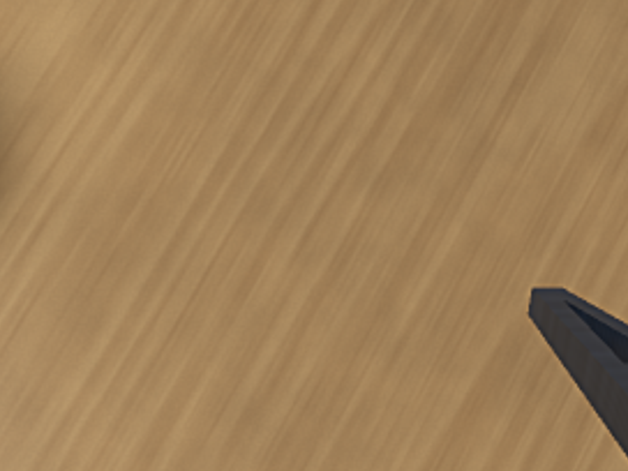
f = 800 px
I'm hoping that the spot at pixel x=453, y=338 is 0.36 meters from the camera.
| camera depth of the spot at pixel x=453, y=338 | 0.279 meters. |
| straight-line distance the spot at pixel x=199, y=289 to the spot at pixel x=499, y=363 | 0.11 meters. |
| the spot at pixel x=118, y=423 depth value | 0.242 meters. |
